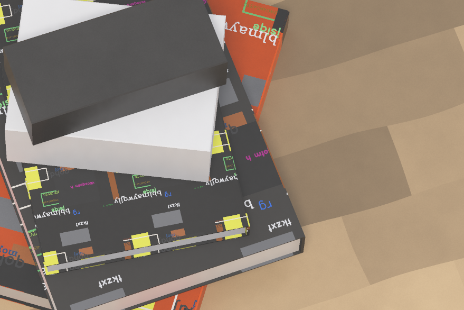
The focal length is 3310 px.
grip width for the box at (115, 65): 0.2 ft
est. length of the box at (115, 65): 0.4 ft
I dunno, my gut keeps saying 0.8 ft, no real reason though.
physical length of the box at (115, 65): 0.4 ft
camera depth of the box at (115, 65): 6.8 ft
